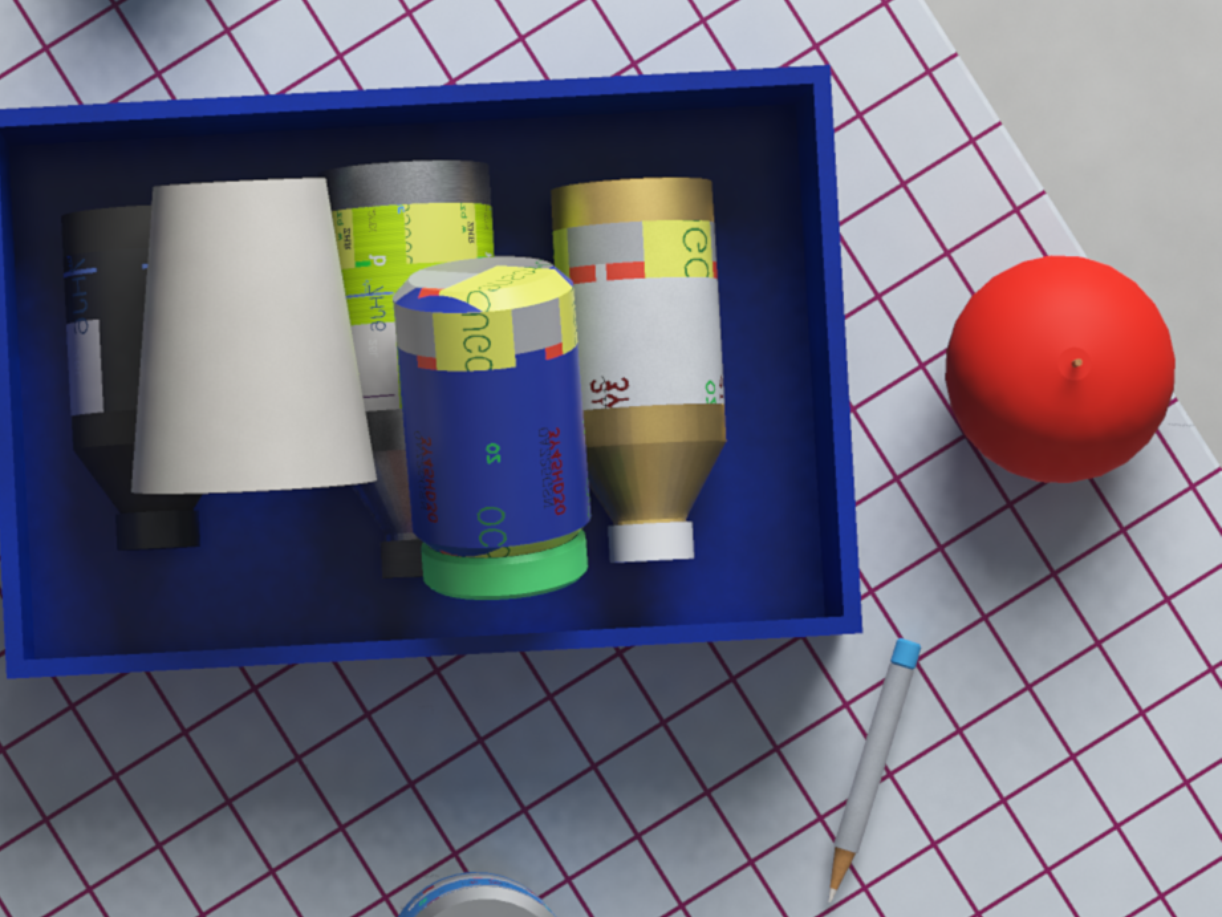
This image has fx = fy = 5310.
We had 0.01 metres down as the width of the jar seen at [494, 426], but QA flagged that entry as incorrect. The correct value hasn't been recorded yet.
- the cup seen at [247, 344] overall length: 0.11 metres
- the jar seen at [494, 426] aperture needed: 0.06 metres
